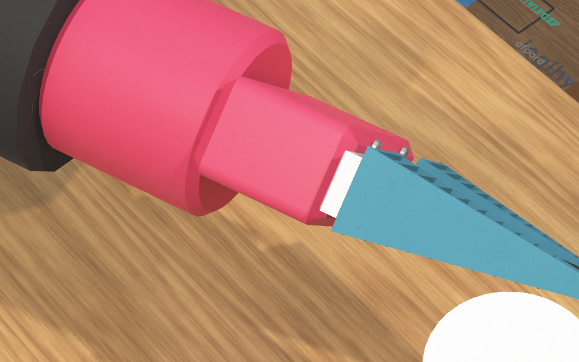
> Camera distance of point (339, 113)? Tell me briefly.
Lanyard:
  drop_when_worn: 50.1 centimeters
I'd say 57 centimeters.
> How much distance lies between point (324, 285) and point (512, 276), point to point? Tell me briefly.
It comes to 17.4 centimeters.
